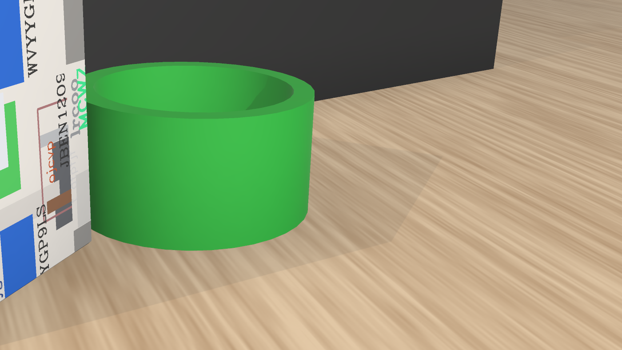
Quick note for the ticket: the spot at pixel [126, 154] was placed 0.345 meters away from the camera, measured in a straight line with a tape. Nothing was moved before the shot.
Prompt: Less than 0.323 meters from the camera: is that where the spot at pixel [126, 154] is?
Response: no

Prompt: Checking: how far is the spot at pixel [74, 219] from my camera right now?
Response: 0.341 meters

